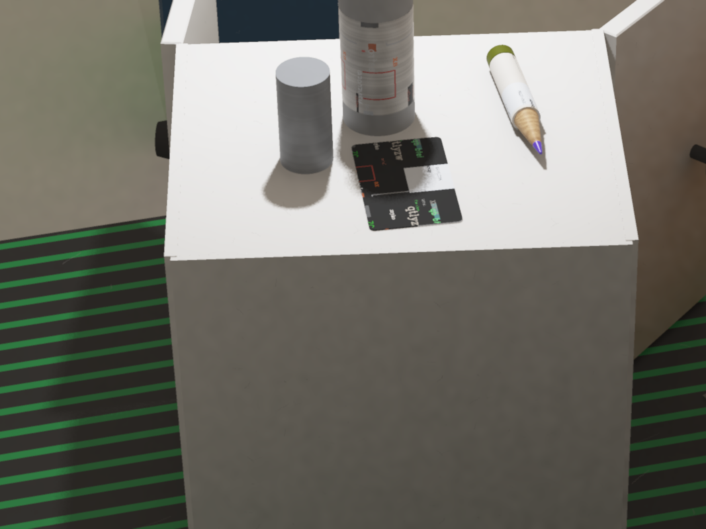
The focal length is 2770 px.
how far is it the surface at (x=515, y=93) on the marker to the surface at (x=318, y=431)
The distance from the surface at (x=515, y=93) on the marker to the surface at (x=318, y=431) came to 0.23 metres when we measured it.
0.23 metres
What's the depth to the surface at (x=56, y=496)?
about 1.81 metres
